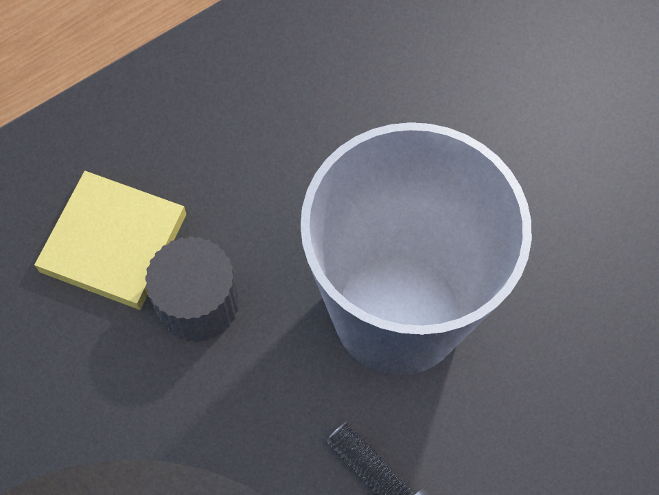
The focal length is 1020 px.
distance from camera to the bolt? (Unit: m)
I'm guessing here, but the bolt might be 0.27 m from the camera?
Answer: Looks like 0.39 m.
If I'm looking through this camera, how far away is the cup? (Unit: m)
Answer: Approximately 0.42 m.
